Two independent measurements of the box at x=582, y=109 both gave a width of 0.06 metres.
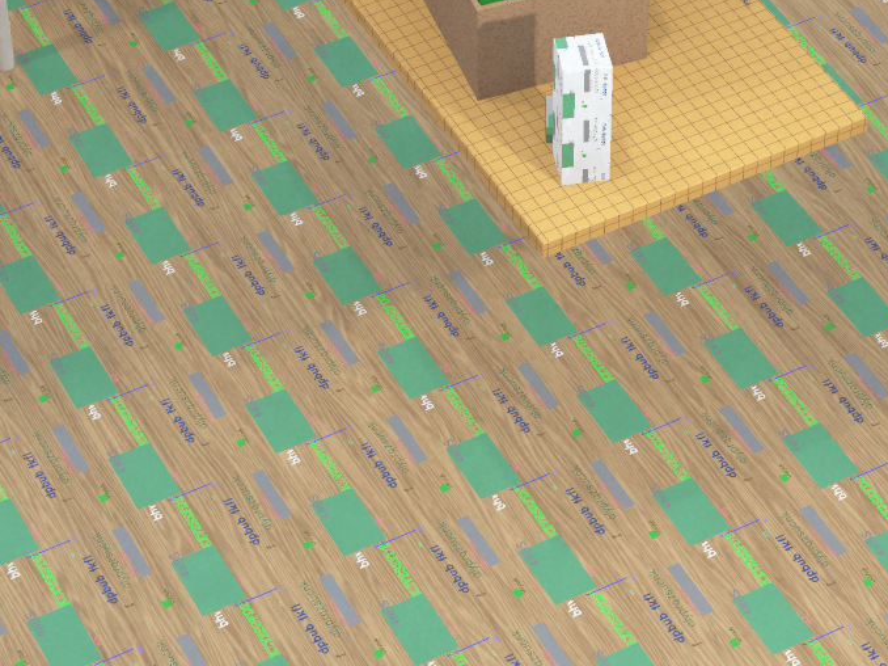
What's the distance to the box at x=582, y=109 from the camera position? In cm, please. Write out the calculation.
Real span = 6.0 cm (given)
Opposite edges: (553, 108), (610, 108)
Span in pixels = 610 − 553 = 57 px
Focal length ≈ 3400 px
Depth = focal length × real span ÷ span in pixels = 3400 × 6.0 ÷ 57 = 357.9 cm
